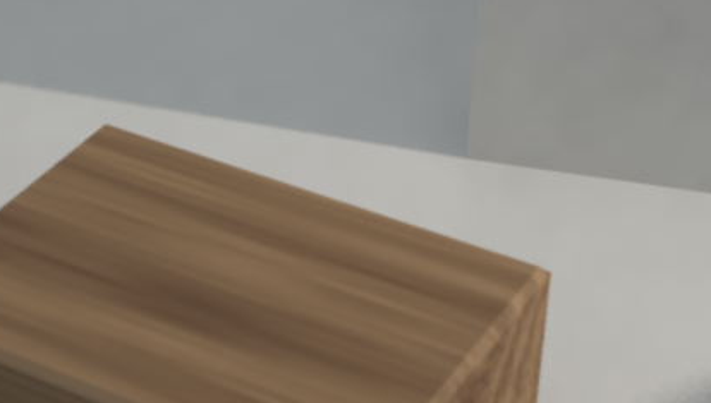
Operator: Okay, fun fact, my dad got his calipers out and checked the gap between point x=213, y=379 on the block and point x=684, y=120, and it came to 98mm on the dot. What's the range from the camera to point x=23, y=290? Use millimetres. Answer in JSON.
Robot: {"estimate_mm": 215}
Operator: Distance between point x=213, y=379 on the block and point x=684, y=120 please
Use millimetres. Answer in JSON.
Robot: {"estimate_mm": 98}
